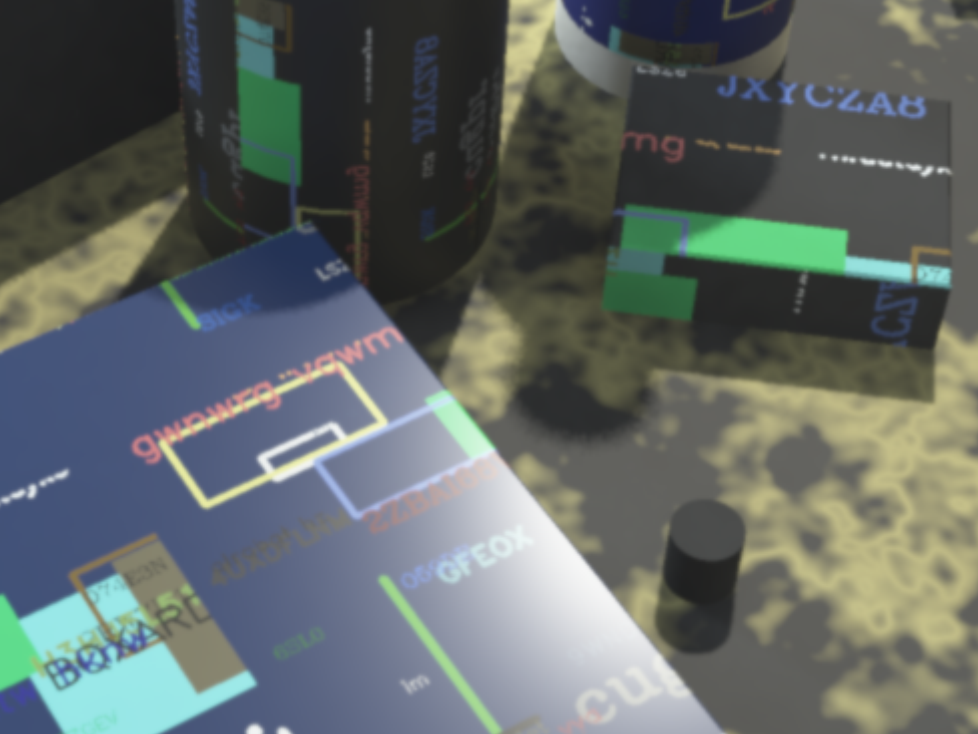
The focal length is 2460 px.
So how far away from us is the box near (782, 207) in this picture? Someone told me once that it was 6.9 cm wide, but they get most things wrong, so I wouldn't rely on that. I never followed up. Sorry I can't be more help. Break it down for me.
True size: about 8.3 cm
Endpoints: (618, 186), (950, 226)
Size in pixels = sqrt((950 - 618)^2 + (226 - 186)^2) = 334 px
Depth = focal length * true size / size in pixels = 2460 * 8.3 / 334 = 61.1 cm
